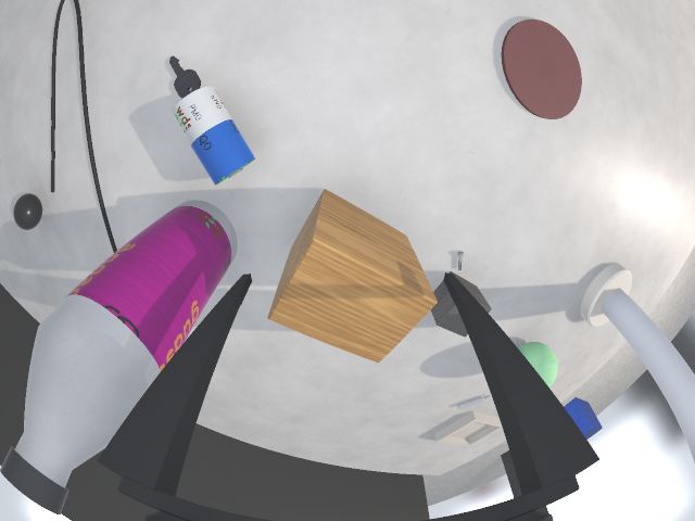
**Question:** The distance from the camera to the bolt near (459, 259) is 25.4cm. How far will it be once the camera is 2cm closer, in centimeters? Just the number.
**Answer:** 23.4

